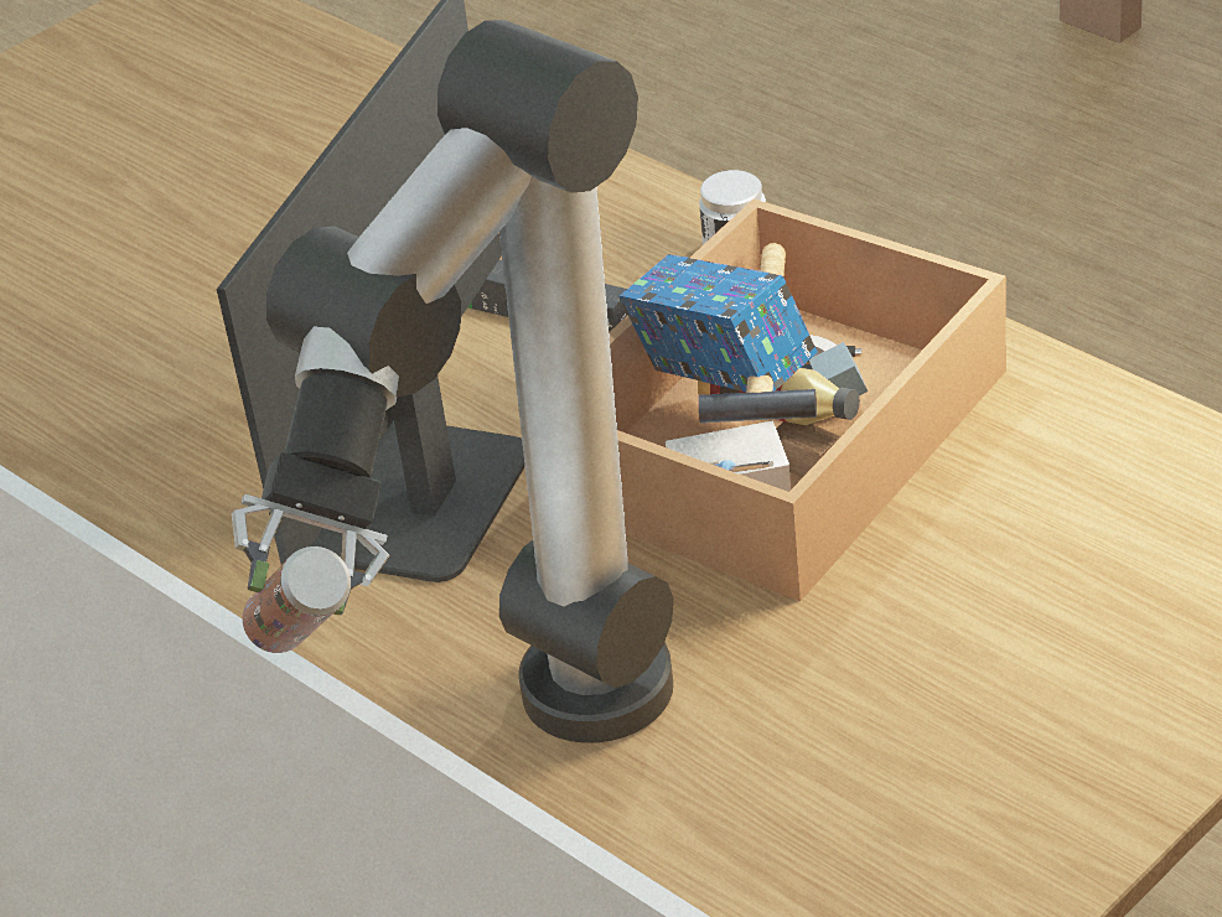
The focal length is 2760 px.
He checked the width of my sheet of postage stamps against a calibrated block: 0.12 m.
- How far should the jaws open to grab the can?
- 0.05 m wide.
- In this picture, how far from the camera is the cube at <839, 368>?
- It's about 2.74 m away.
